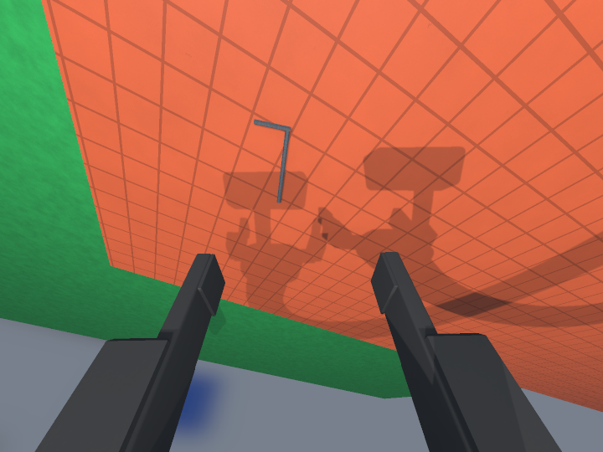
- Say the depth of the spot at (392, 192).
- 0.195 metres, roughly.
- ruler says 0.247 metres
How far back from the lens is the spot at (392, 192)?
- No need to estimate: it's 0.247 metres.
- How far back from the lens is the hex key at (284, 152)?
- 0.22 metres.
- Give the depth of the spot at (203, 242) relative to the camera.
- Depth: 0.349 metres.
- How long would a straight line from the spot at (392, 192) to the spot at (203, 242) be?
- I get 0.292 metres.
